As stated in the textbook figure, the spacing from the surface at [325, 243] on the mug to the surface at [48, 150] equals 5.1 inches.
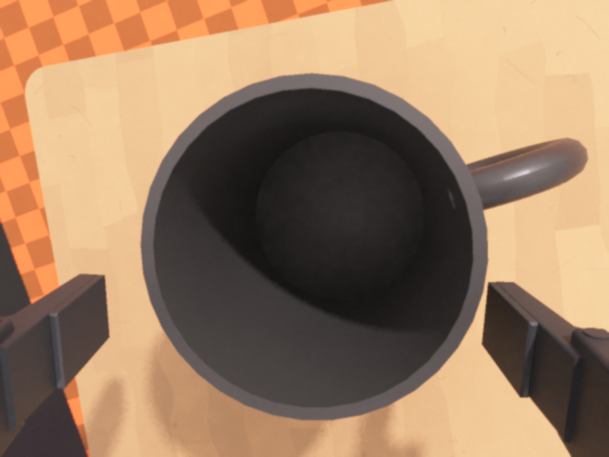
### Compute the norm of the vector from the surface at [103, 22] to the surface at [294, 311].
About 5.8 inches.

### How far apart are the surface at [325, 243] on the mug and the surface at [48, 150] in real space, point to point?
5.1 inches.

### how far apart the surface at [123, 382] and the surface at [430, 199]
About 6.3 inches.

